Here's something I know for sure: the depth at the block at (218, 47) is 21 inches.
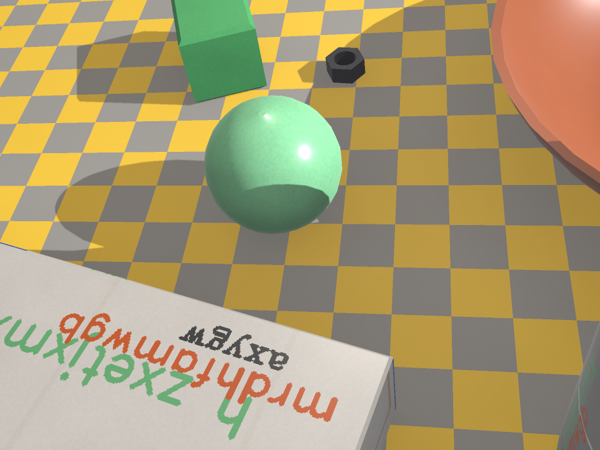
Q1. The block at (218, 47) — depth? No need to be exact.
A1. 21 inches

